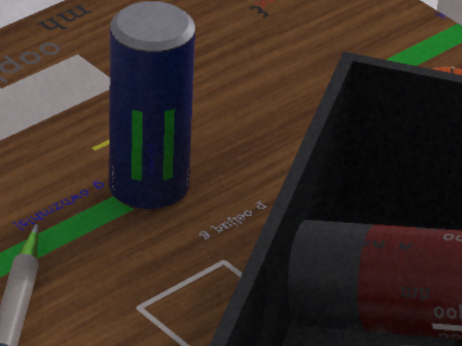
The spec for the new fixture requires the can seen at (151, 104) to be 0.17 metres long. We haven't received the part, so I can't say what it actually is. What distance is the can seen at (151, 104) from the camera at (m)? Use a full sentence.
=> The range from the camera to the can seen at (151, 104) is 1.4 metres.
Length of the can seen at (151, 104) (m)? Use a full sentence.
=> Along its longest axis, the can seen at (151, 104) measures 0.14 metres.
